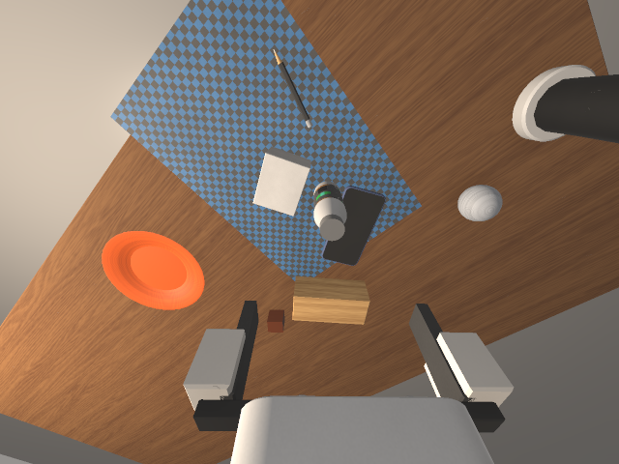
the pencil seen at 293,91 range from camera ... 13 in
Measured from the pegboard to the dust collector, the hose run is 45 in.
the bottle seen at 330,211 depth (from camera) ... 12 in
